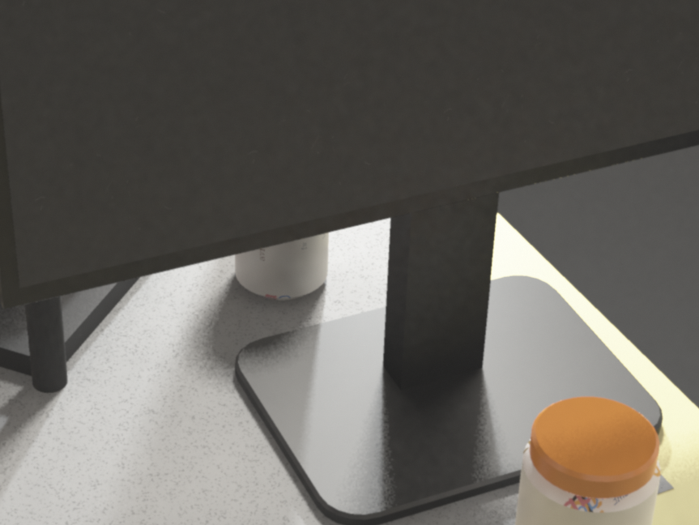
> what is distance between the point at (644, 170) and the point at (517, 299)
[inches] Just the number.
60.3
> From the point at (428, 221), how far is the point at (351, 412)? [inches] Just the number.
5
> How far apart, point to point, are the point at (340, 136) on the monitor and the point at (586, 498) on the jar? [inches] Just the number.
8.8
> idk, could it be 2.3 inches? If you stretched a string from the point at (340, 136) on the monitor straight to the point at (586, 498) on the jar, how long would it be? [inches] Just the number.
8.8
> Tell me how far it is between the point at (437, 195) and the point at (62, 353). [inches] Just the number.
9.8
